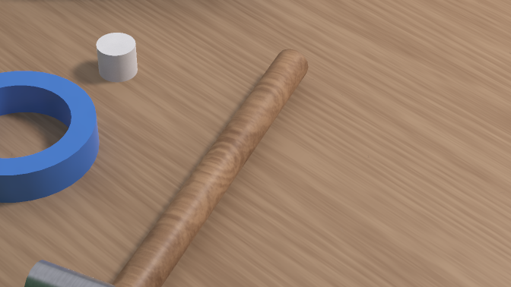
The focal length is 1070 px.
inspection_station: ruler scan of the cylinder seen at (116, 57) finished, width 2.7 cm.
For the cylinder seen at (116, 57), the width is 2.7 cm.
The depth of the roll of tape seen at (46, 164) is 66.1 cm.
